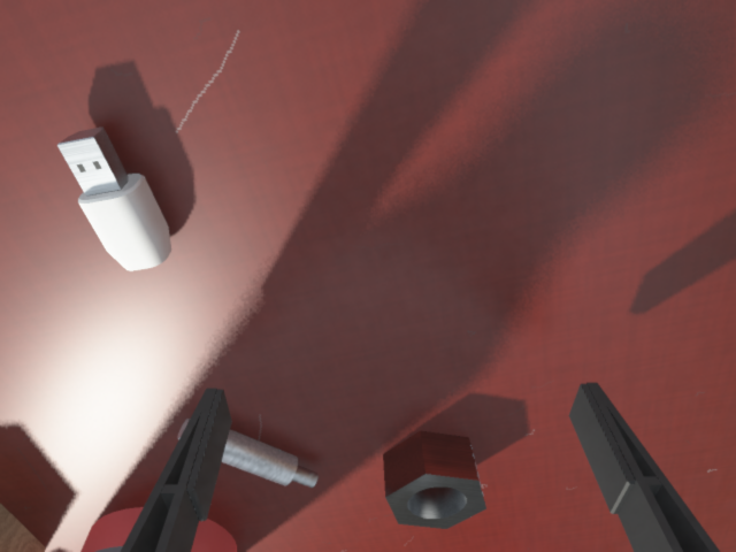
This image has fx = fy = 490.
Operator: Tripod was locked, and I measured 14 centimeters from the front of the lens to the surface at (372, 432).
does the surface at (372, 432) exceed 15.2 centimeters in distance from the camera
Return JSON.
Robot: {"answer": false}
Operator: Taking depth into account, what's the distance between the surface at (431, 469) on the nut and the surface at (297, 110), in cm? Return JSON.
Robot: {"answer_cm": 9.7}
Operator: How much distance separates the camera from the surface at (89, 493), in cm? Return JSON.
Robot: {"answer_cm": 15.4}
